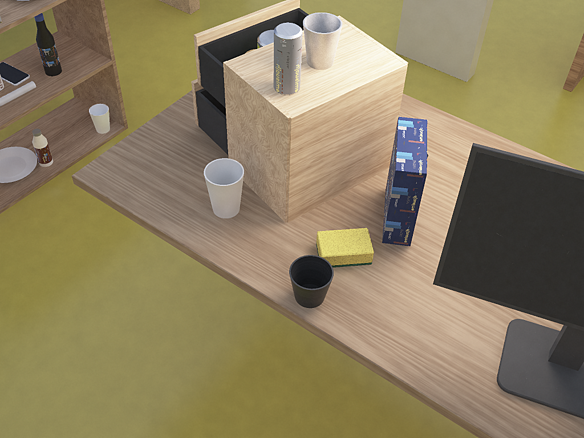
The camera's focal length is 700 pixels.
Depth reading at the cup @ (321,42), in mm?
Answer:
Roughly 1379 mm.
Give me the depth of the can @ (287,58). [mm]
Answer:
Around 1309 mm.
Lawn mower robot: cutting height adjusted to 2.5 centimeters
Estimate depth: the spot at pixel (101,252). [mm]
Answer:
The depth is 2412 mm.
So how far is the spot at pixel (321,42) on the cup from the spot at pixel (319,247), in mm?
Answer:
Around 414 mm, point to point.
